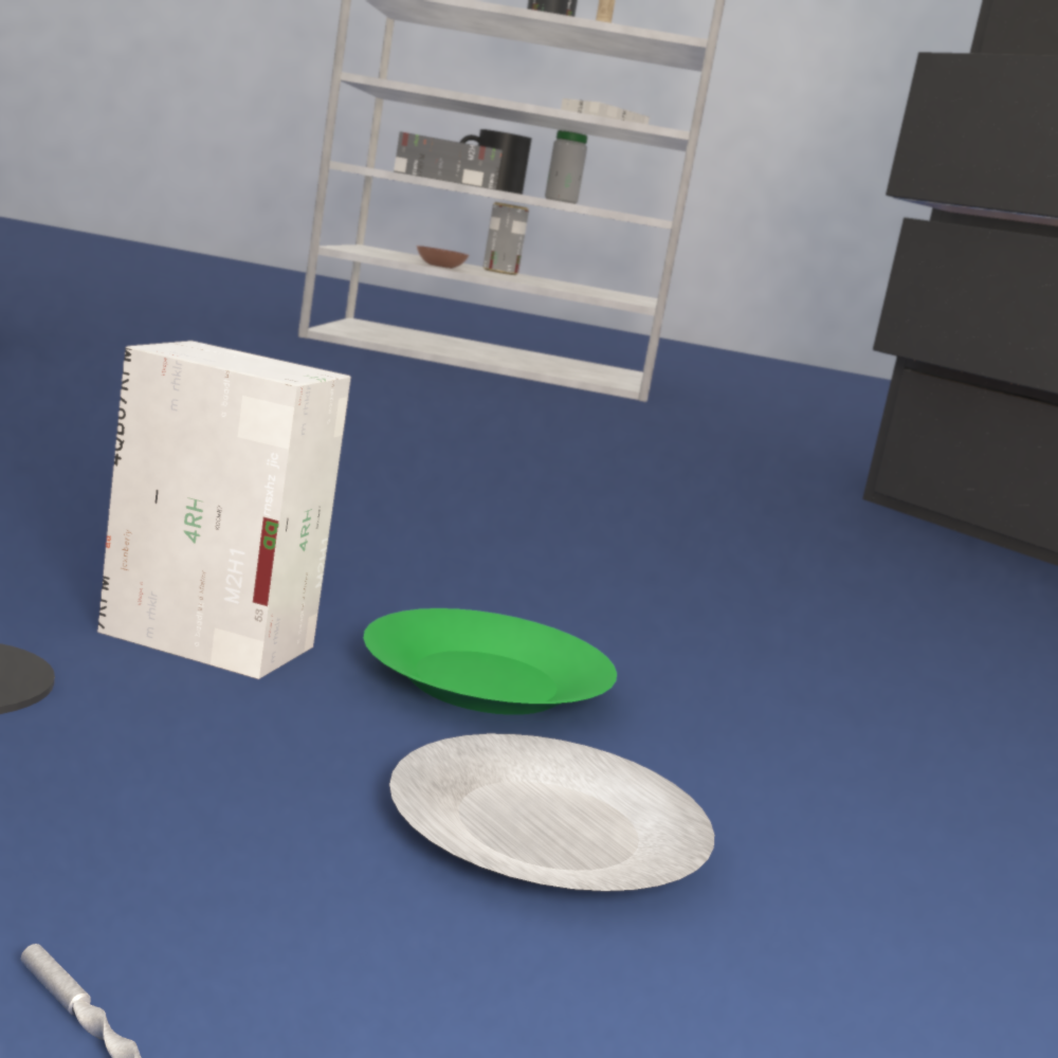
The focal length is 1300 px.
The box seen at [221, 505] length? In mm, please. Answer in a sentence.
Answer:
The longest visible dimension of the box seen at [221, 505] is 175 mm.
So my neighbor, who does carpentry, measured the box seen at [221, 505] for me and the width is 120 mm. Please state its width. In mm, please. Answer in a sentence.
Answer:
For the box seen at [221, 505], the width is 120 mm.
